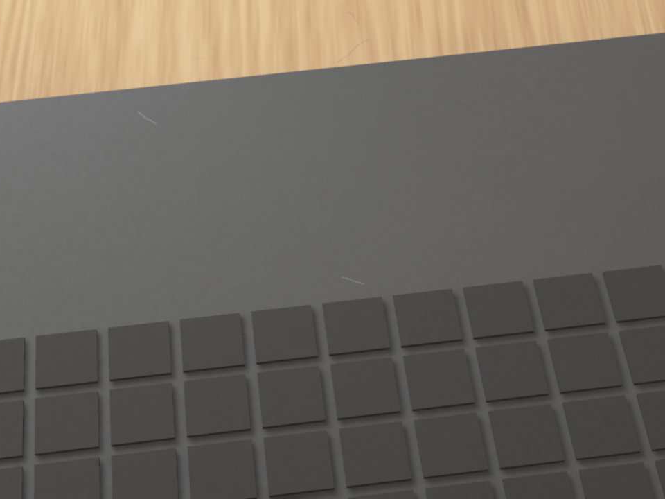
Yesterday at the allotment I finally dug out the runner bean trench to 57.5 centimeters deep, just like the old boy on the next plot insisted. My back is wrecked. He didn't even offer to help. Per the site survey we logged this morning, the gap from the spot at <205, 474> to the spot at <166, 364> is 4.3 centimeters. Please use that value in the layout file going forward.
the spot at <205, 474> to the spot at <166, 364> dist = 4.3 centimeters
